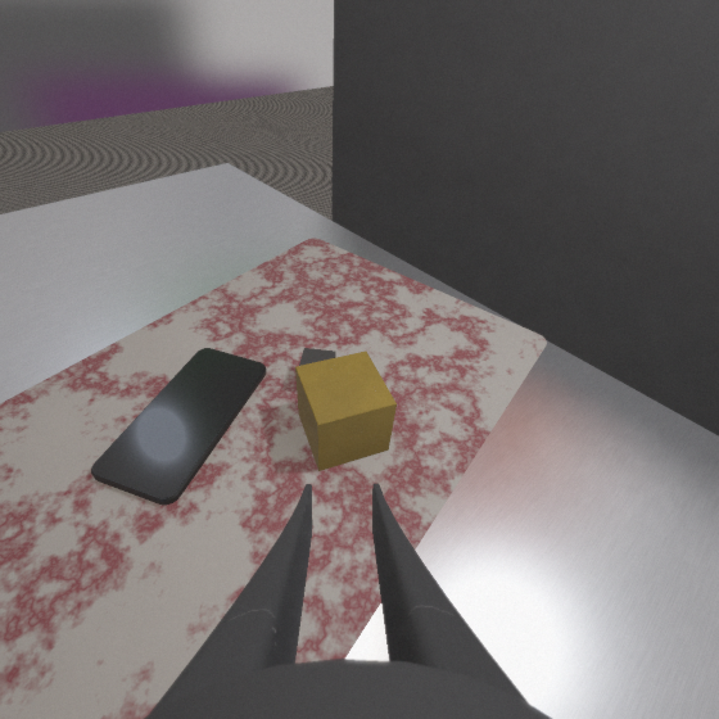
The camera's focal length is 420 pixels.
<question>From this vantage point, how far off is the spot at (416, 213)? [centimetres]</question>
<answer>Looks like 87.5 cm.</answer>
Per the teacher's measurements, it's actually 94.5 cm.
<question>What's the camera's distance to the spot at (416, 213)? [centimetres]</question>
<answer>That's given as 94.5 cm.</answer>
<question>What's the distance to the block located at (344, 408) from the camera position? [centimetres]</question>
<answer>Depth: 32.7 cm.</answer>
